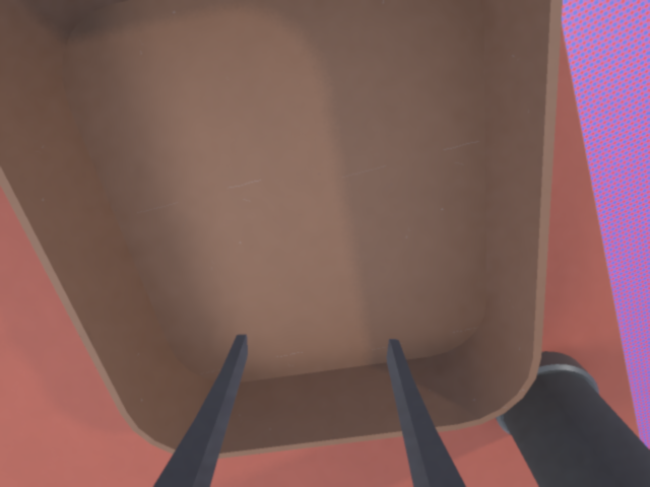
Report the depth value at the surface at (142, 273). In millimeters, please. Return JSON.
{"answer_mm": 287}
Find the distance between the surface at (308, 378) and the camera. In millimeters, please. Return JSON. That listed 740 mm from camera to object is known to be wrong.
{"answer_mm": 317}
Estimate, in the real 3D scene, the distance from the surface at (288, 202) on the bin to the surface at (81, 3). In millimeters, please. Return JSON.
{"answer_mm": 167}
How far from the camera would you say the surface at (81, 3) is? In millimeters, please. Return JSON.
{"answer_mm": 205}
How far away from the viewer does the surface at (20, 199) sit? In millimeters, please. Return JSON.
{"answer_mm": 193}
